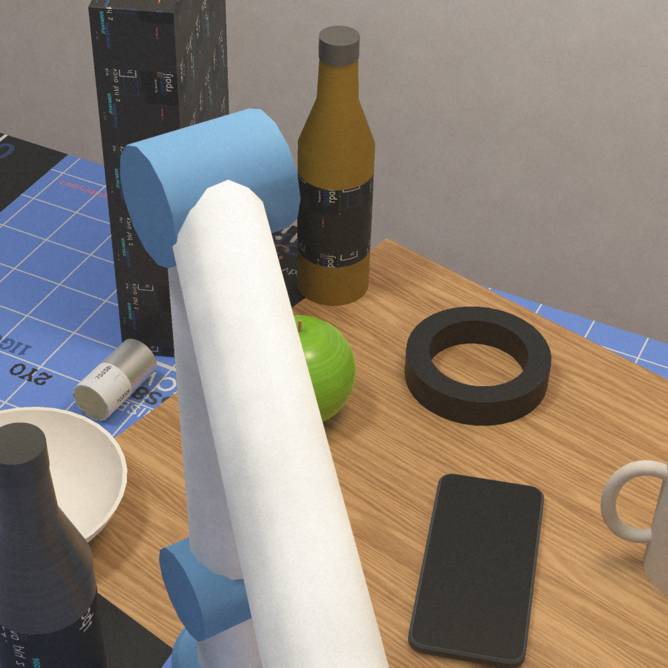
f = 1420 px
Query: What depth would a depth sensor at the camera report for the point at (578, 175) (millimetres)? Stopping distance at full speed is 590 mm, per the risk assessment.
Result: 1465 mm
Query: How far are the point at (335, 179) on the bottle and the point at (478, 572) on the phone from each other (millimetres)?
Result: 323 mm
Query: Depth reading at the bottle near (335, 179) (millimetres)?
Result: 1079 mm
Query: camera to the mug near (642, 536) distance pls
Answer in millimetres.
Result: 940 mm
